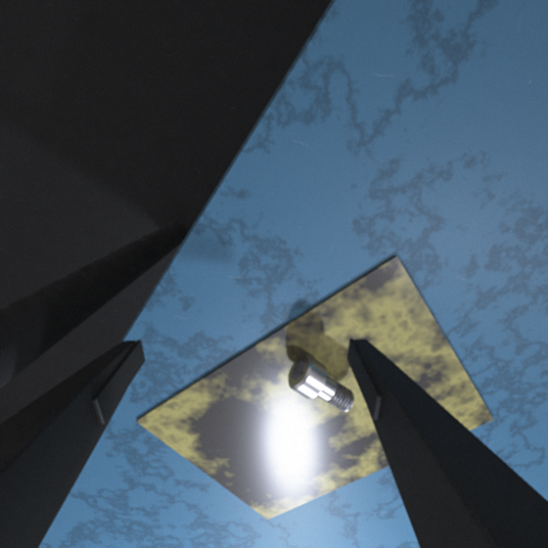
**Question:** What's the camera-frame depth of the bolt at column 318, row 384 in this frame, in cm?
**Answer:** 20.4

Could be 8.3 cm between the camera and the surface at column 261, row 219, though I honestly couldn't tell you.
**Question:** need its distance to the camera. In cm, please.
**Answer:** 18.7

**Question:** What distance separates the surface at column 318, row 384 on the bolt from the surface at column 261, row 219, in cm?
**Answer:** 13.6

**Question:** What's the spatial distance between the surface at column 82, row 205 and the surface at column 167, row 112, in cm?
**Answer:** 48.9

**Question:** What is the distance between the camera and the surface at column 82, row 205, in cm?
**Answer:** 99.8

